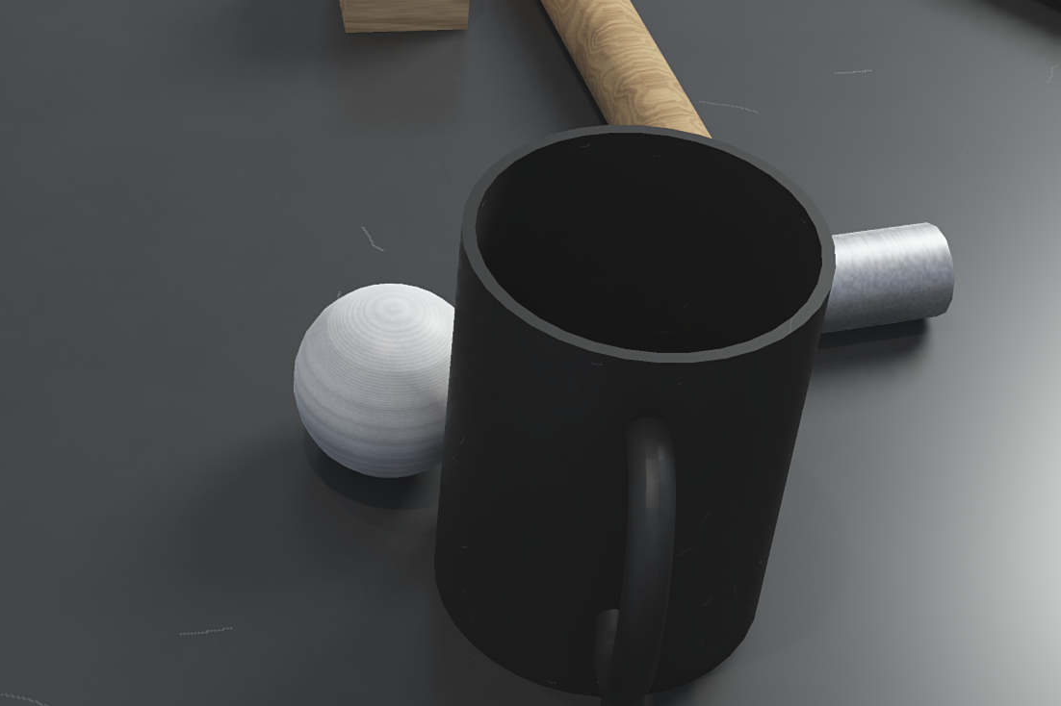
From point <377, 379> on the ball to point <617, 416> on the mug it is 4 inches.
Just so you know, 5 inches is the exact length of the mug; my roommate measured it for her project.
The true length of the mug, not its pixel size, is 5 inches.
